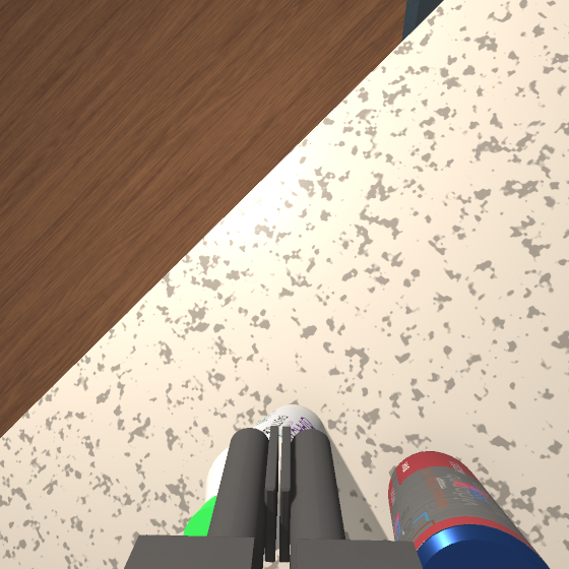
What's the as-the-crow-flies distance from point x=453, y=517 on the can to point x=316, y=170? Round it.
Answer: Taking depth into account, point x=453, y=517 on the can and point x=316, y=170 are 11 inches apart.
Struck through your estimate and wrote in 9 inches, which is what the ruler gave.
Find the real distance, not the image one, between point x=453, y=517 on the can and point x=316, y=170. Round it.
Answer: A string stretched from point x=453, y=517 on the can to point x=316, y=170 would measure 9 inches.
